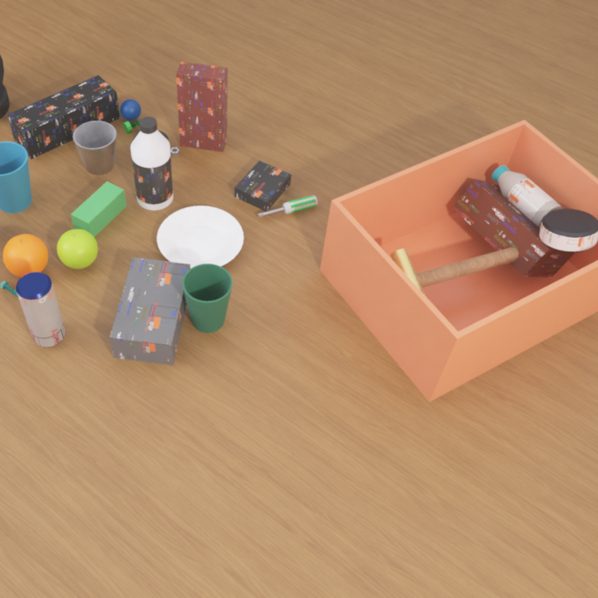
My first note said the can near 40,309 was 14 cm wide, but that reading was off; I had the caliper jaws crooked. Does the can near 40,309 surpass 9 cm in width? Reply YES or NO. NO
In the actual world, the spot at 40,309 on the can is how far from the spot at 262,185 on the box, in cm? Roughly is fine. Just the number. 50
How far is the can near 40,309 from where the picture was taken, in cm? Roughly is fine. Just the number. 113
